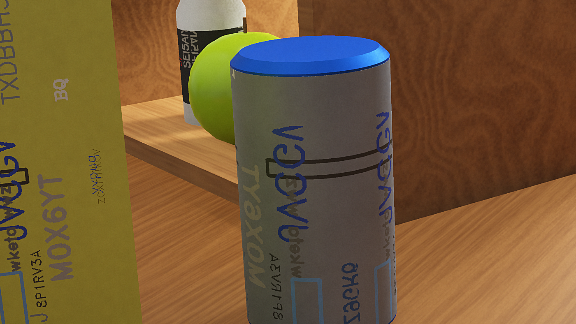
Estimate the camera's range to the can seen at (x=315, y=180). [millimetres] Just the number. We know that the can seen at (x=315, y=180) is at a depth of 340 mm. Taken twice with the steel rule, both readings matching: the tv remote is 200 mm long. 340
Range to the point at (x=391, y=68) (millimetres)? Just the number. 451
